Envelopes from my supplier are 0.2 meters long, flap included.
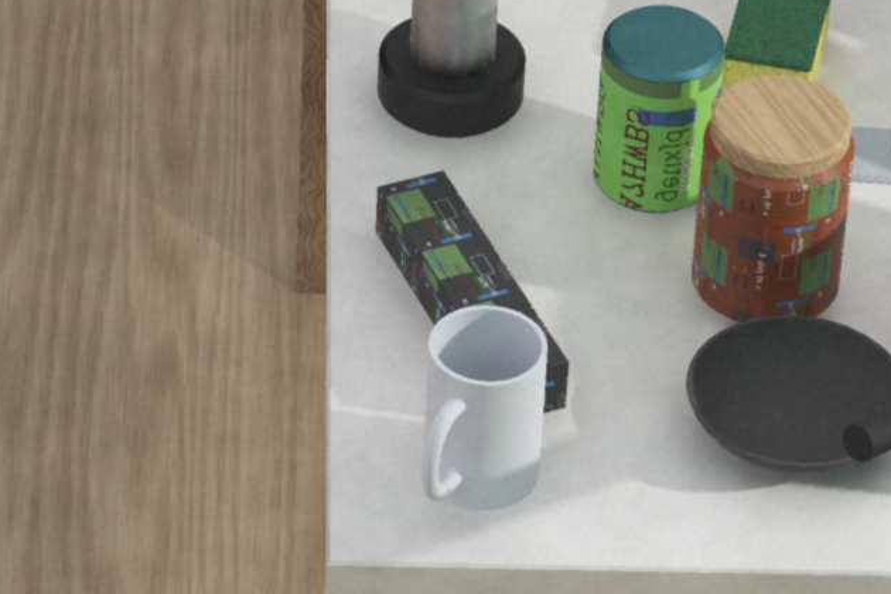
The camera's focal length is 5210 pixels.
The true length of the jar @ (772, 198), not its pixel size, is 0.14 meters.
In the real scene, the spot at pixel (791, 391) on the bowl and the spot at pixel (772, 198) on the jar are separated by 0.12 meters, point to point.
